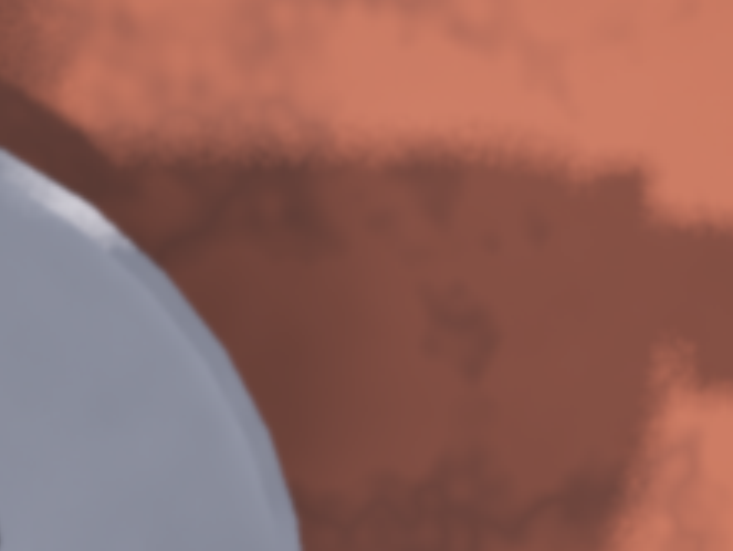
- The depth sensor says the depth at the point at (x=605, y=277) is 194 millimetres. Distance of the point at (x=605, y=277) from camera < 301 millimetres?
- yep
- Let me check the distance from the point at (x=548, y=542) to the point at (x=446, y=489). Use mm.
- 17 millimetres
